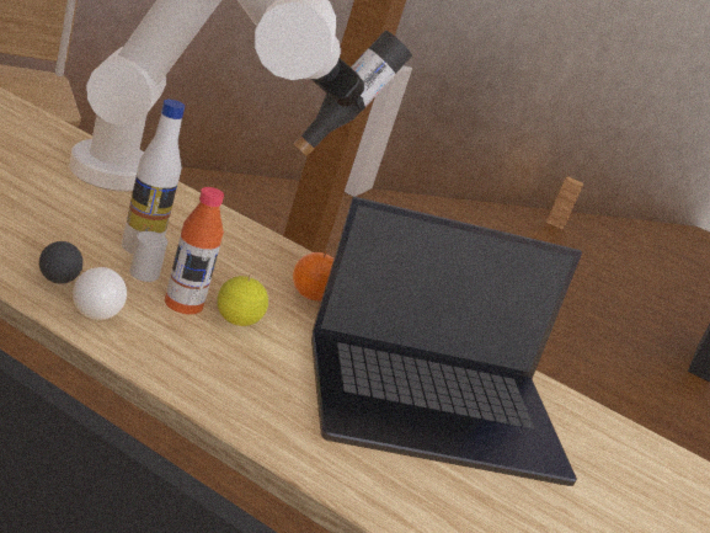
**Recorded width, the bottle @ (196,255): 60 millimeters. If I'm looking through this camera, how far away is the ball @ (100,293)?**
1313 millimeters

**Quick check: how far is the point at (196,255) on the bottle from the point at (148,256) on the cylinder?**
114 millimeters

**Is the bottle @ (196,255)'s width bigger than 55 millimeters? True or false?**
True

